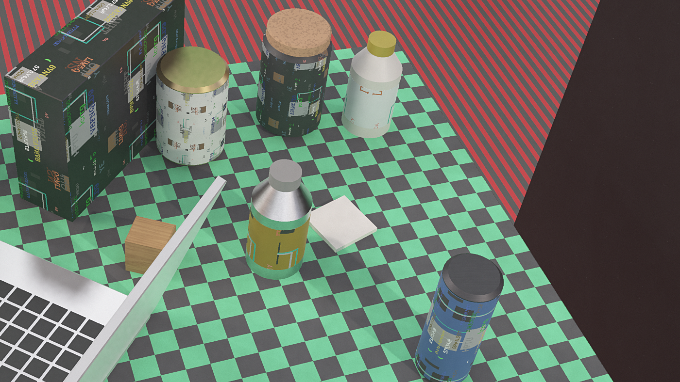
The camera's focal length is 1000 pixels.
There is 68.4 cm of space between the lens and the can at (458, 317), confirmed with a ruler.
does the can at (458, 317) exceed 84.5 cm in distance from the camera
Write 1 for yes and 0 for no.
0
